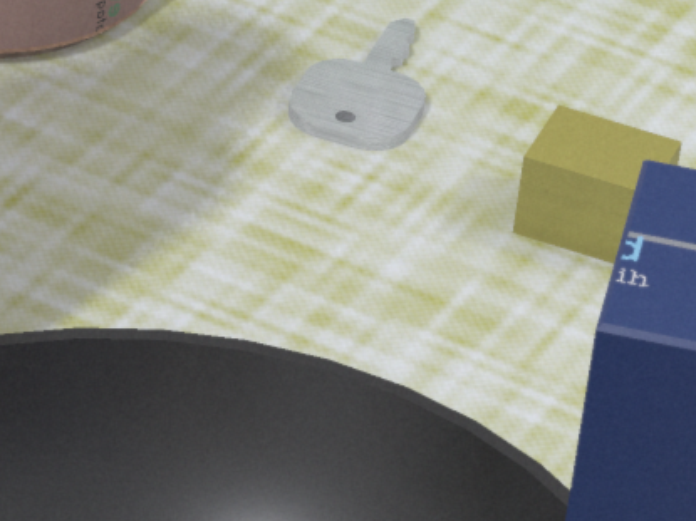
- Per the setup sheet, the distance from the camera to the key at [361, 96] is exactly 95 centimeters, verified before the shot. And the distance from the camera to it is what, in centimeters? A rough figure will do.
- That's 95 centimeters.
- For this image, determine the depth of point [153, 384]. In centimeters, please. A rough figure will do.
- 83 centimeters from the camera.
